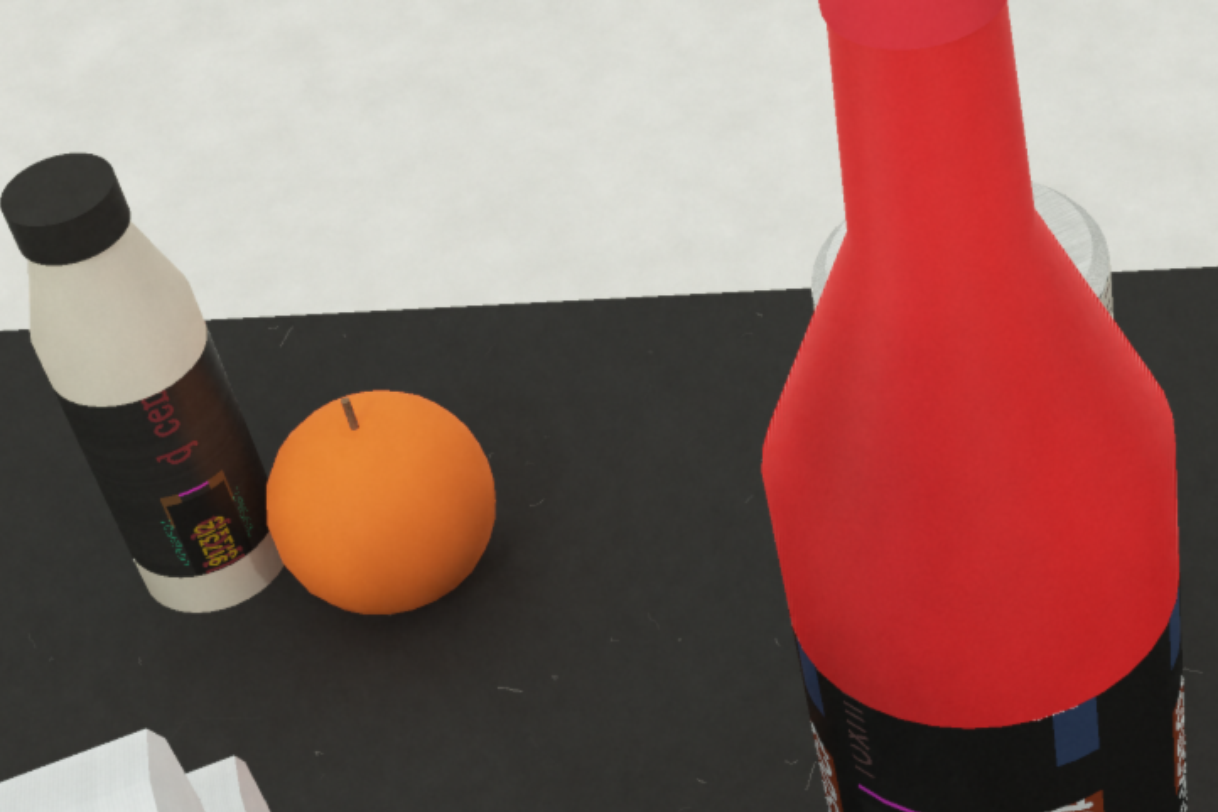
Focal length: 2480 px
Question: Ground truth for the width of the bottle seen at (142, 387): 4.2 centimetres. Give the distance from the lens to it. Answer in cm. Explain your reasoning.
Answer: Real span ≈ 4.2 cm (from the question)
Endpoints: (67, 415), (215, 346)
Span in the image = √((215 − 67)² + (415 − 346)²) = 163 px
Distance = focal length × real span ÷ span in the image = 2480 × 4.2 ÷ 163 = 63.9 cm
